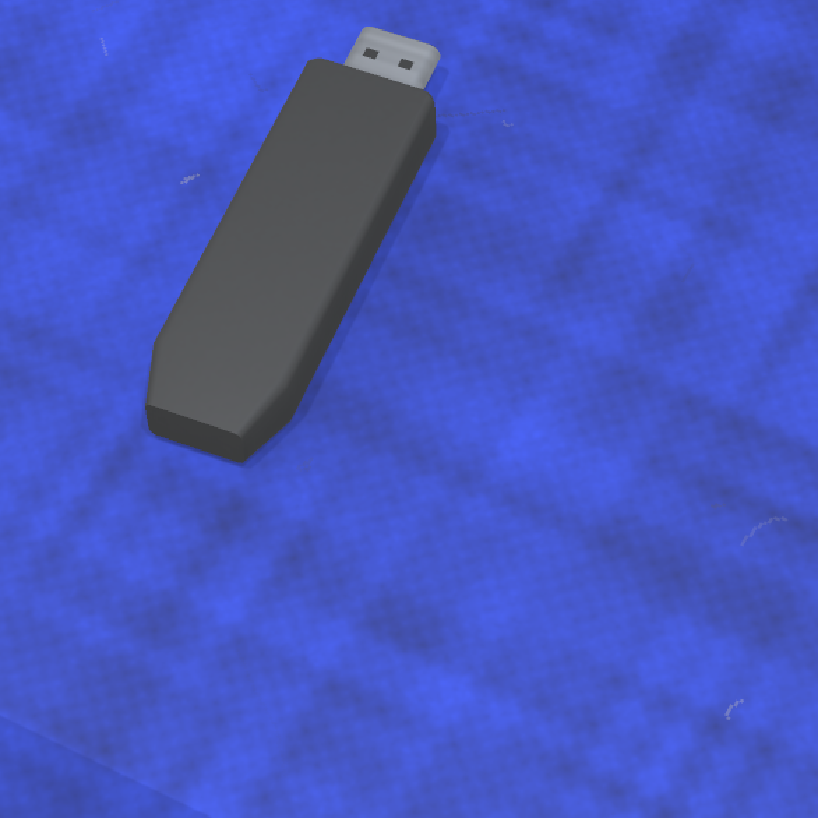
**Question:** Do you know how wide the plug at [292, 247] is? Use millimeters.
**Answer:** 14 mm

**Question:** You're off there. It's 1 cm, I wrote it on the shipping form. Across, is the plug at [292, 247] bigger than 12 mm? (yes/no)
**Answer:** No

